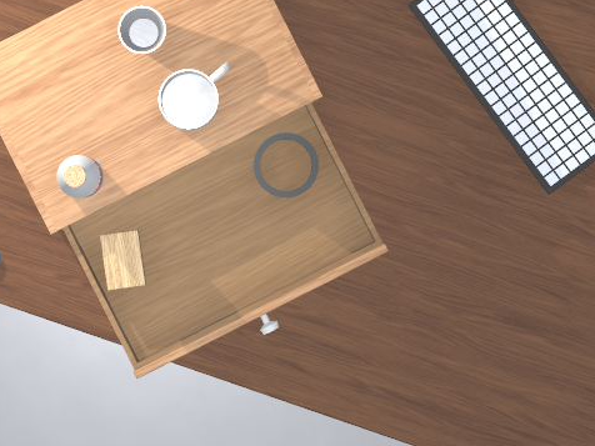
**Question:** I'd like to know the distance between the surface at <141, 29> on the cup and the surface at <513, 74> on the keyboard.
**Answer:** 0.6 metres

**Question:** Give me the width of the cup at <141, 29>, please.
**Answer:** 0.07 metres

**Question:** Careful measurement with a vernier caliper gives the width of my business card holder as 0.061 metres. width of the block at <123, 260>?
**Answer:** 0.06 metres

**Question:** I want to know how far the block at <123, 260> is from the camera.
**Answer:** 4.55 metres

